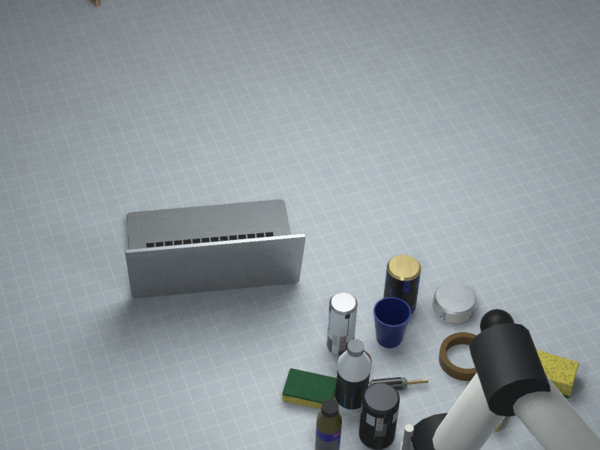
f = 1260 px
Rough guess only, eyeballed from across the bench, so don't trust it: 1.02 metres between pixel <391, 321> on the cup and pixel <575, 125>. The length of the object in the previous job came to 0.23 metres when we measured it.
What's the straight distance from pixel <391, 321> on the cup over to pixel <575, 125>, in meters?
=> 0.75 metres
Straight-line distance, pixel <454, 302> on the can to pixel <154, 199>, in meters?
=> 0.68 metres
